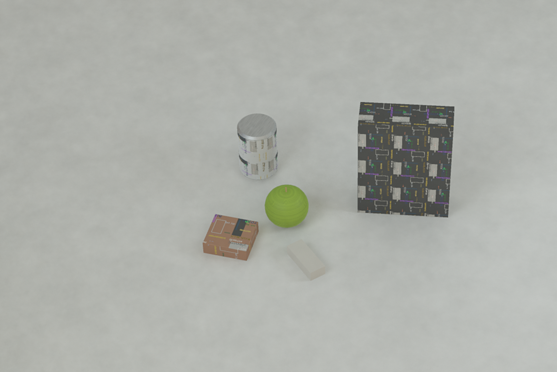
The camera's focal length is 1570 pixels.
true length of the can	0.13 m.
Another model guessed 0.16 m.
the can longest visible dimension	0.13 m.
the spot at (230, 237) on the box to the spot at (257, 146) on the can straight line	0.19 m.
